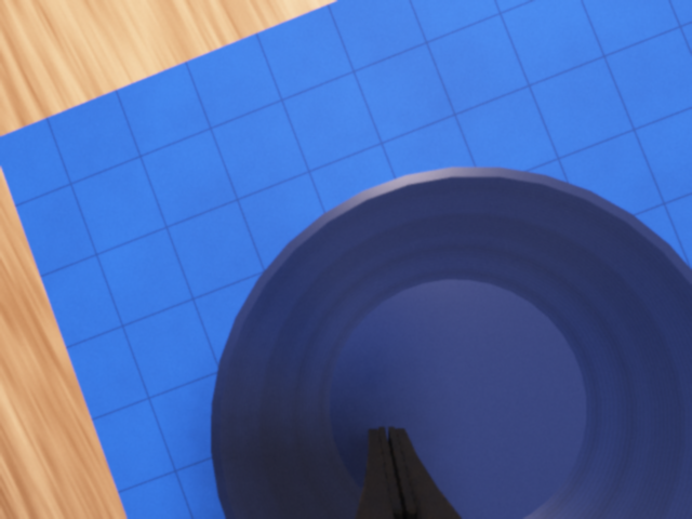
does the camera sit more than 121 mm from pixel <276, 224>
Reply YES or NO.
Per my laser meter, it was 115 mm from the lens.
NO
